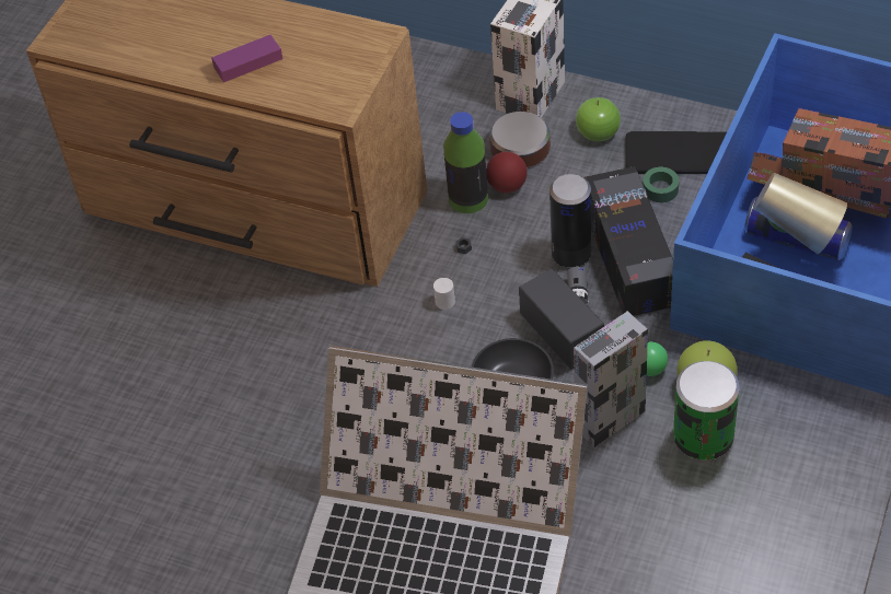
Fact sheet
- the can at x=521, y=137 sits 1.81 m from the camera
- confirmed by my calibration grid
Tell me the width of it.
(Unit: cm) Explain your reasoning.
Depth = 181.0 cm (as stated)
Endpoints: (490, 127), (550, 146)
Size in pixels = √((550 − 490)² + (146 − 127)²) = 63 px
Focal length ≈ 1700 px
Actual size = depth × size in pixels ÷ focal length = 181.0 × 63 ÷ 1700 = 6.7 cm
